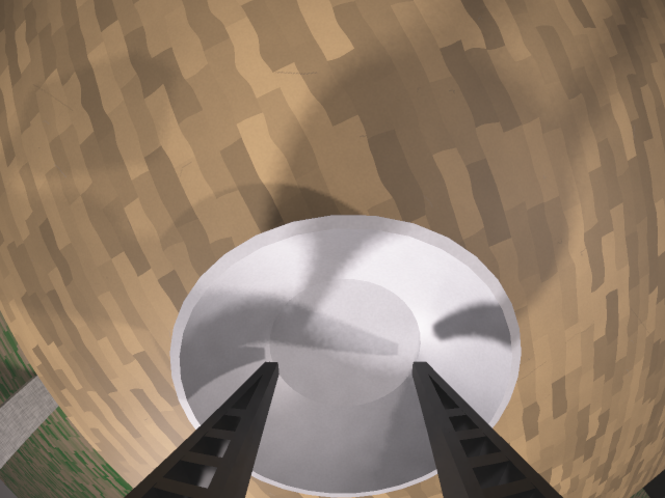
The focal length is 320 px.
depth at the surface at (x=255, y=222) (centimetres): 10
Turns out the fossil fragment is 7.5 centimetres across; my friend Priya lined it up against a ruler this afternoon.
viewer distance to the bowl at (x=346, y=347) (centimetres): 11
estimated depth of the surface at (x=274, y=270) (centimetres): 9
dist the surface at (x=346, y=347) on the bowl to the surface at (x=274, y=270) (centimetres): 4
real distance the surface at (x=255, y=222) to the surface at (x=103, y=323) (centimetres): 8
